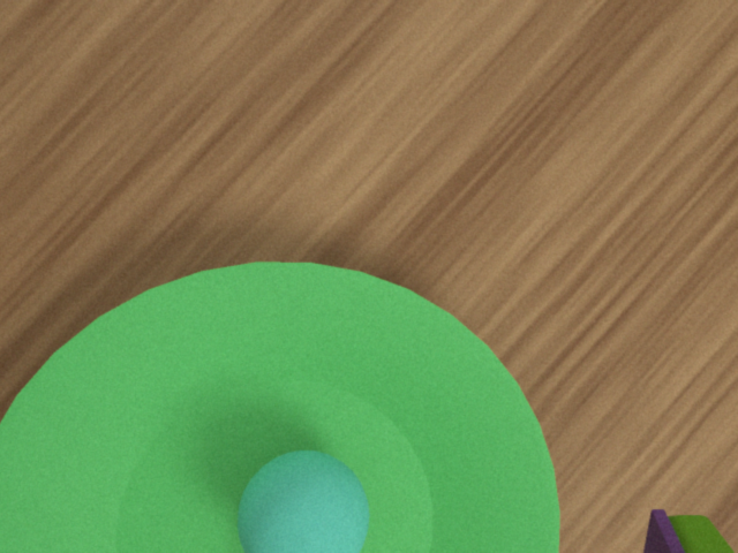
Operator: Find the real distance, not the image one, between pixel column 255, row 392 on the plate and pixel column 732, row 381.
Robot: Roughly 17.4 centimetres.
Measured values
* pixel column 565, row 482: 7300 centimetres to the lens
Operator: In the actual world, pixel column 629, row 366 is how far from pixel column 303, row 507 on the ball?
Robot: Roughly 12.9 centimetres.
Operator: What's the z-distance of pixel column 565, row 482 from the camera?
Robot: It looks closer to 27.3 centimetres, so I'd double-check that 7300 centimetres.
